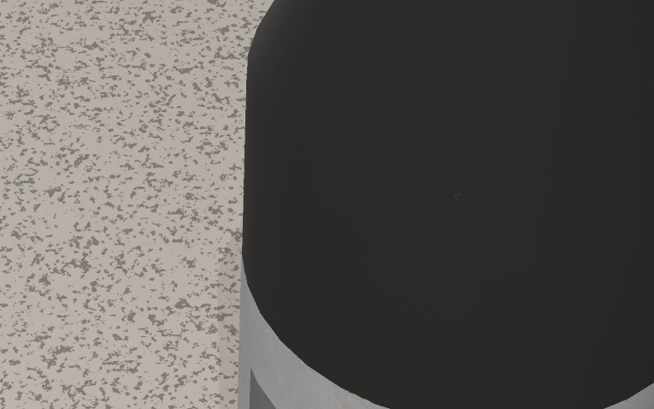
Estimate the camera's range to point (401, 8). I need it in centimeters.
It's roughly 31.6 centimetres from the lens.
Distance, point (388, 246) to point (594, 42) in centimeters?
Estimated: 4.1 centimetres.
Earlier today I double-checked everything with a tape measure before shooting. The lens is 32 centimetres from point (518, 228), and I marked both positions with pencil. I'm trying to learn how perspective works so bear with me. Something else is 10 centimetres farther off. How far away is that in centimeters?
Going by the figure you gave, it's 42 centimetres.
